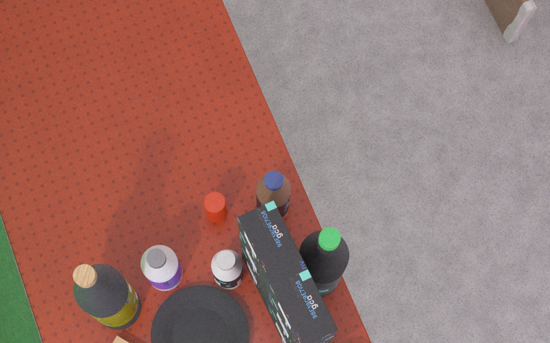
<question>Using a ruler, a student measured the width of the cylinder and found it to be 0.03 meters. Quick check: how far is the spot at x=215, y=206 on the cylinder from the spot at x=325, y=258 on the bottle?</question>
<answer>Straight line: 0.23 meters.</answer>
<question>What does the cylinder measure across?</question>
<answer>0.03 meters wide.</answer>
